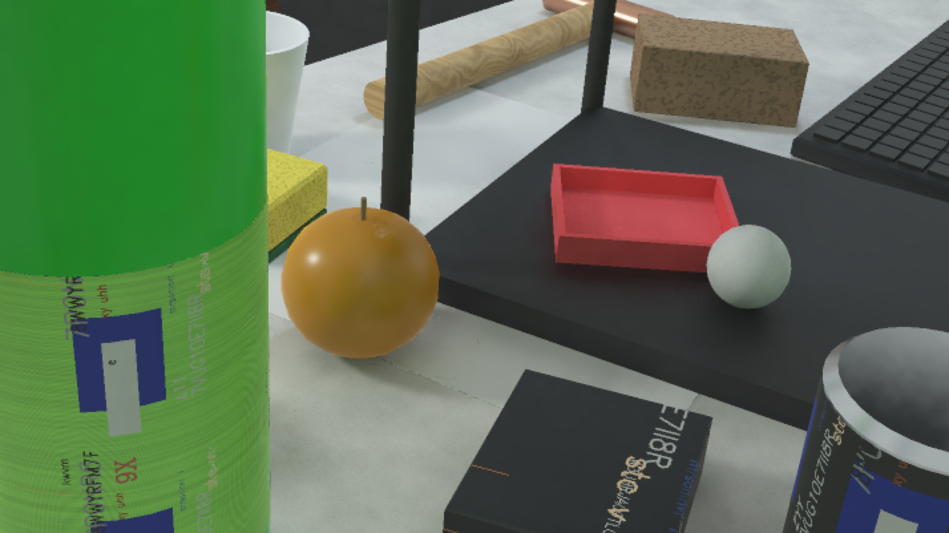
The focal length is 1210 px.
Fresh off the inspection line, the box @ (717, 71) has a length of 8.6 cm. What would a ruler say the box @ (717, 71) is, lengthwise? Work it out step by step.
Physical size ≈ 8.6 cm (from the question)
There's nothing to calculate: the length is 8.6 cm.
